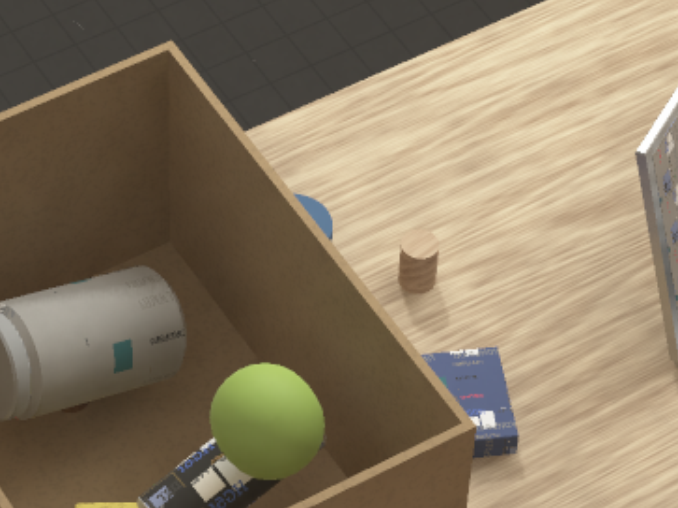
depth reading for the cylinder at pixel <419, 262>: 2.39 m
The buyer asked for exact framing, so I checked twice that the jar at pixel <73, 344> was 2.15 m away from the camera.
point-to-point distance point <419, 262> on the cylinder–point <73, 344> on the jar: 0.29 m
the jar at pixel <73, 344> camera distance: 2.15 m
